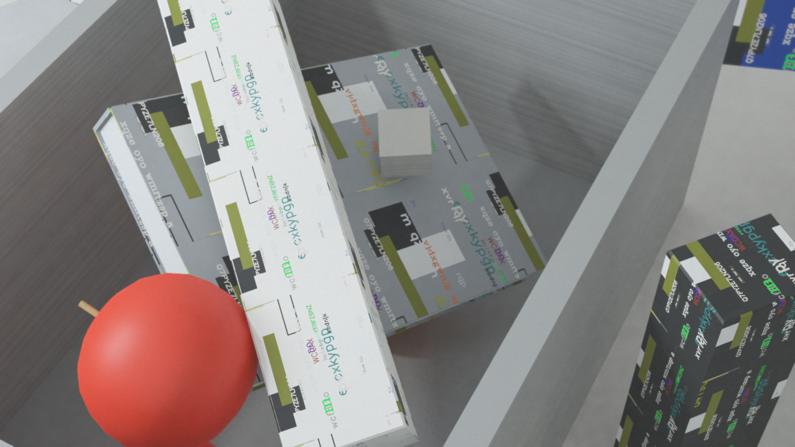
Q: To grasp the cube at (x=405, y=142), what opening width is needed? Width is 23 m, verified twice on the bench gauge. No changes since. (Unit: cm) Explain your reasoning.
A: 23 m can't be right, so I'll go by the picture.
Depth ≈ 56.1 cm
Edges: (378, 143), (430, 141)
Size in pixels = √((430 - 378)² + (143 - 141)²) = 52 px
Focal length ≈ 1250 px
True size = depth · size in pixels / focal length = 56.1 · 52 / 1250 = 2.3 cm
